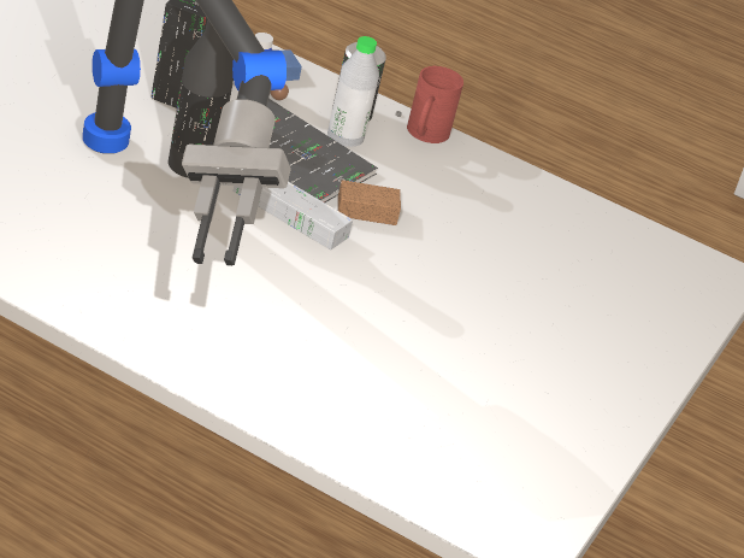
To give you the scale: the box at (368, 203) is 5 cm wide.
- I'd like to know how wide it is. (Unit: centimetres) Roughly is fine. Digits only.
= 5
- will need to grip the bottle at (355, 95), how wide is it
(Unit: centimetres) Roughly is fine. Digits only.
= 5
